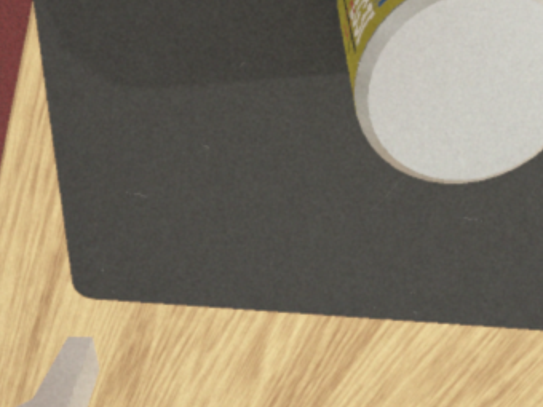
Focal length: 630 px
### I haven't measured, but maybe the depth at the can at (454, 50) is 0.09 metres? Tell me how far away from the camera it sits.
0.19 metres.

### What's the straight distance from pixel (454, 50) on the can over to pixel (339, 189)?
0.17 metres.

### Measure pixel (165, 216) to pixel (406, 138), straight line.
0.19 metres.

